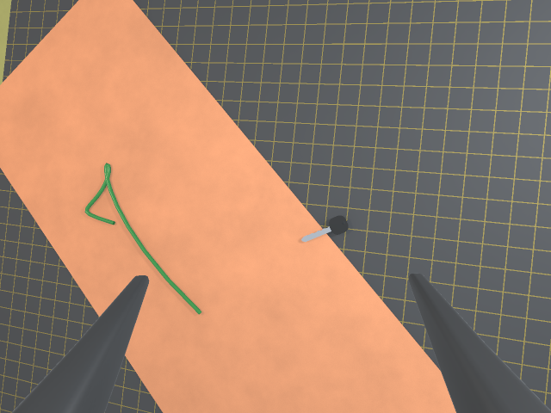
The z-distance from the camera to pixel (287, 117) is 38.1cm.
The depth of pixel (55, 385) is 8.7cm.
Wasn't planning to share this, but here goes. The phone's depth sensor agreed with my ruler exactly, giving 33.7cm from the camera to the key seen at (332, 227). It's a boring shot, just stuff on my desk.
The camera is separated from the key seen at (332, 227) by 33.7cm.
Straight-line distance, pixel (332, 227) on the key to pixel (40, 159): 36.2cm.
